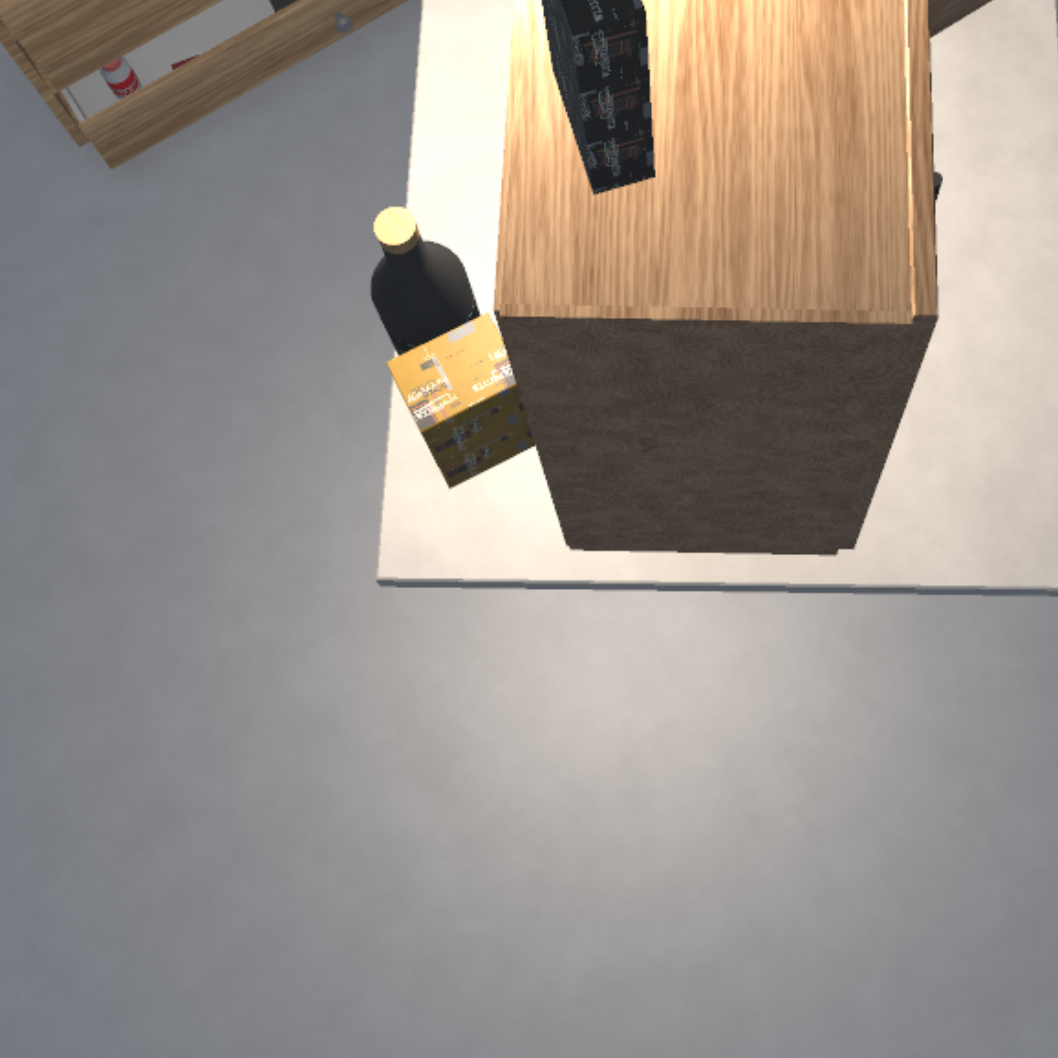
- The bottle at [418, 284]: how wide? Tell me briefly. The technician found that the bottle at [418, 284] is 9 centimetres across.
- No need to estimate: it's 9 centimetres.
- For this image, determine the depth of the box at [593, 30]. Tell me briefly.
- That's 104.3 centimetres.
